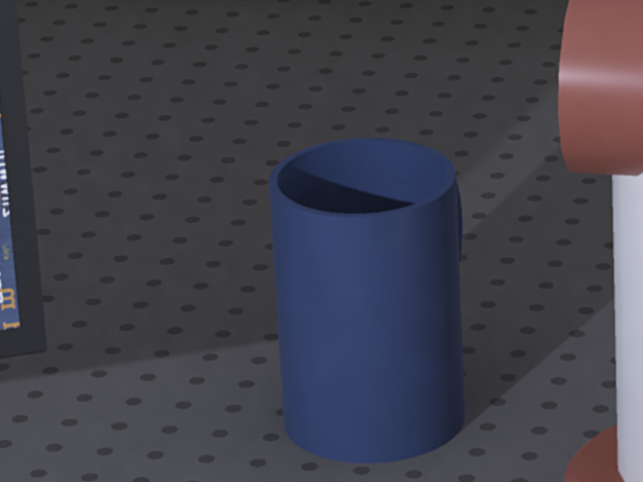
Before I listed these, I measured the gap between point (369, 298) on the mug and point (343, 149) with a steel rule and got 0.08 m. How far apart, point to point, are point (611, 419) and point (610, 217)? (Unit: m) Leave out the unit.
0.19
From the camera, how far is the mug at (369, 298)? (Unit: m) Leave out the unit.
1.61
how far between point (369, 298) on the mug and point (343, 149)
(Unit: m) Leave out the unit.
0.08
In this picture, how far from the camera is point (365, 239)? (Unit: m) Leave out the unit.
1.59
